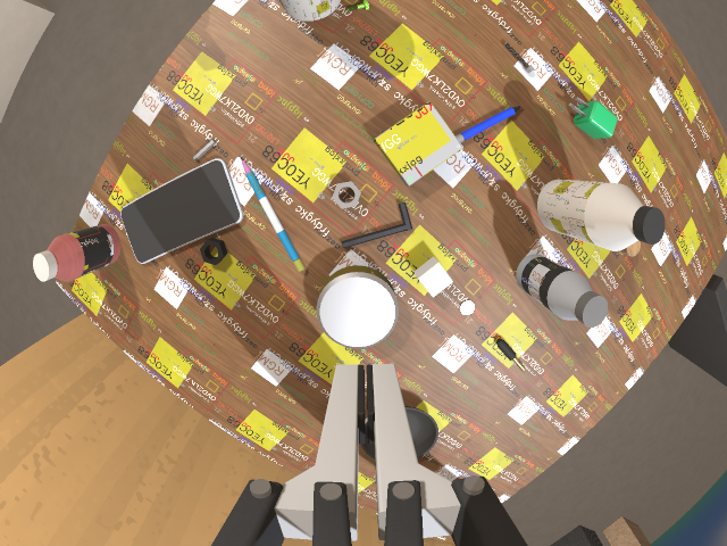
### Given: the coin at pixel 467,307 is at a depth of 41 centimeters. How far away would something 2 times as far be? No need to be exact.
82 centimeters

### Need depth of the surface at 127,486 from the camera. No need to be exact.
39 centimeters

